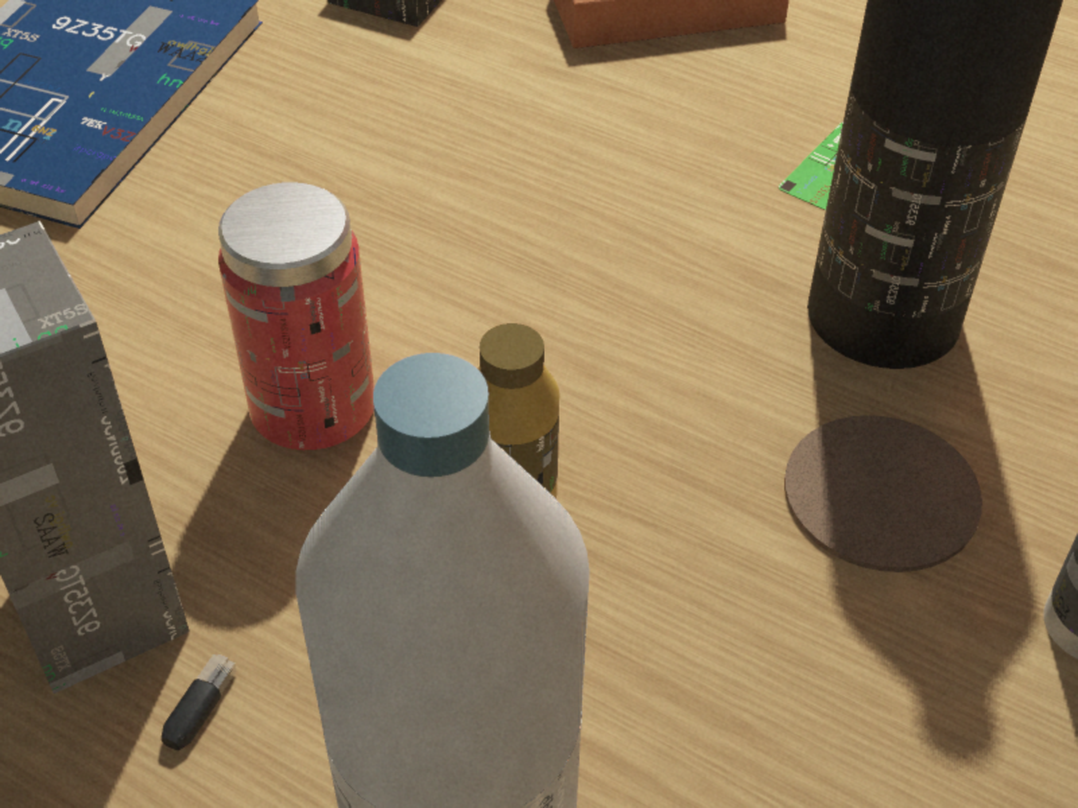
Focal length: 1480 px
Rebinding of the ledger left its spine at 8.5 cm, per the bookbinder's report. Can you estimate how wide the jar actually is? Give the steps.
Distance ≈ 72.3 cm
Endpoints: (232, 329), (365, 302)
Size in pixels = sqrt((365 - 232)^2 + (329 - 302)^2) = 136 px
Physical size = distance * size in pixels / focal length = 72.3 * 136 / 1480 = 6.6 cm
